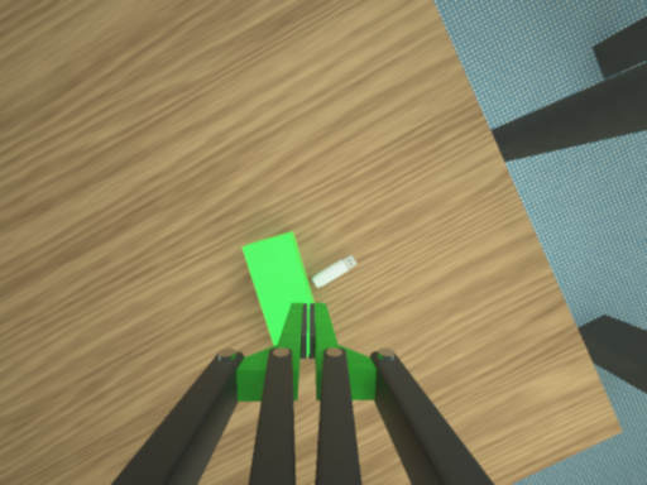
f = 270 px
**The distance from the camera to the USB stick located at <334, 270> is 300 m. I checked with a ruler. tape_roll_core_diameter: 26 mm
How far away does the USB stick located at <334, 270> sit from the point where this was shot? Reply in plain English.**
It looks closer to 298 mm, so I'd double-check that 300 m.

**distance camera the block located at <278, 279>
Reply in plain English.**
That's 280 mm.

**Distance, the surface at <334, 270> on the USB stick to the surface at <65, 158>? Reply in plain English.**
Somewhere around 306 mm.

